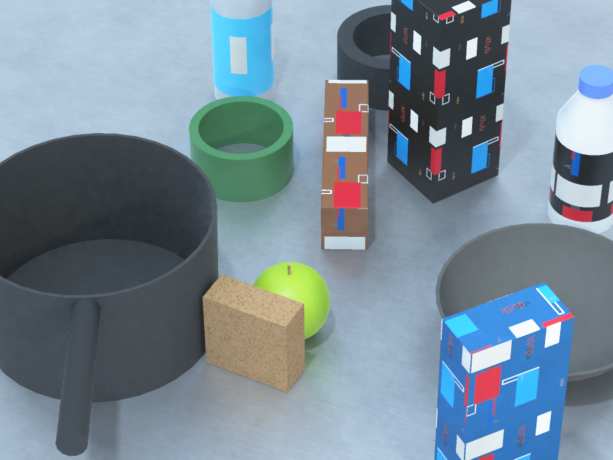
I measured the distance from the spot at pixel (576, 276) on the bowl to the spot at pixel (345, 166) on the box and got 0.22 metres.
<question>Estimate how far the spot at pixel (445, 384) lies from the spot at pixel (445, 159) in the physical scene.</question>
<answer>0.36 metres.</answer>
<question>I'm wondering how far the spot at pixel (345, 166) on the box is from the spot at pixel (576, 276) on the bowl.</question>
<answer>0.22 metres.</answer>
